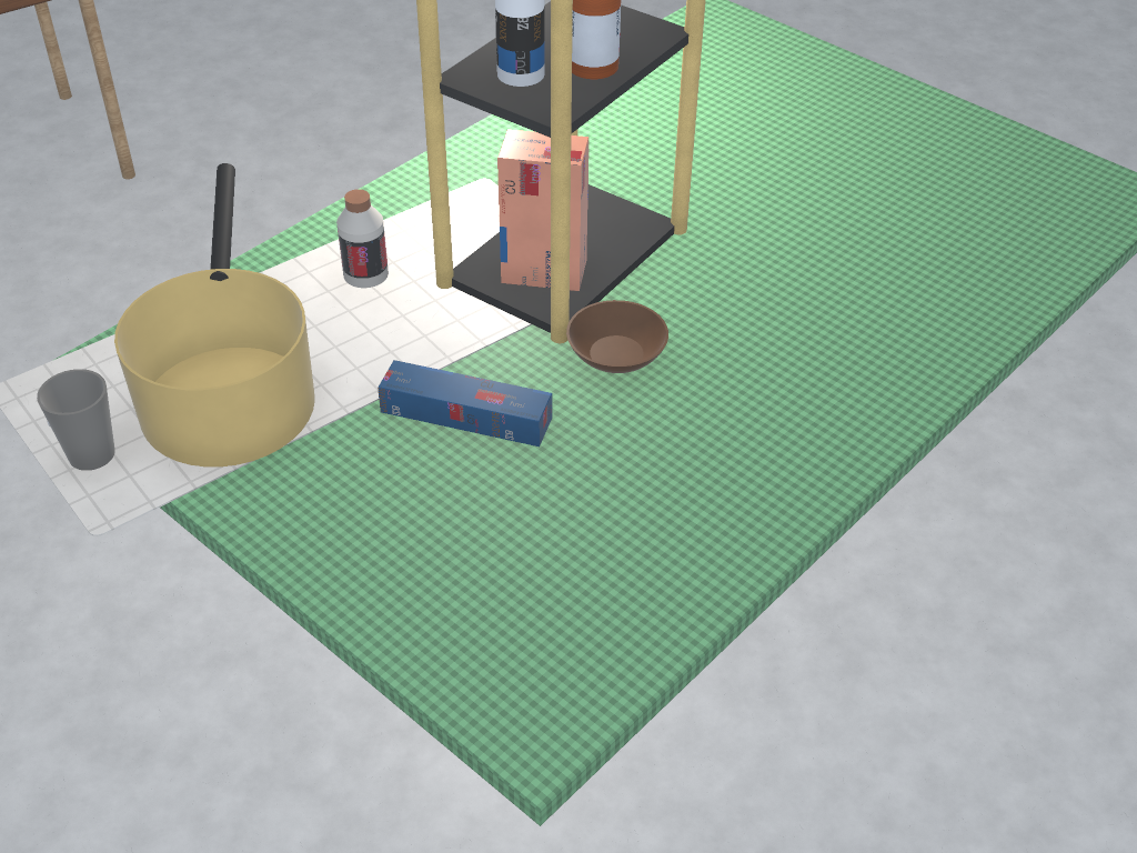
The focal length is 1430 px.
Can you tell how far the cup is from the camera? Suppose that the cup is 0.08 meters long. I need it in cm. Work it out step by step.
Physical span ≈ 8.0 cm (as stated)
Edges: (62, 373), (107, 463)
Apparent span = sqrt((107 - 62)^2 + (463 - 373)^2) = 101 px
Distance = focal length * physical span / apparent span = 1430 * 8.0 / 101 = 113.3 cm
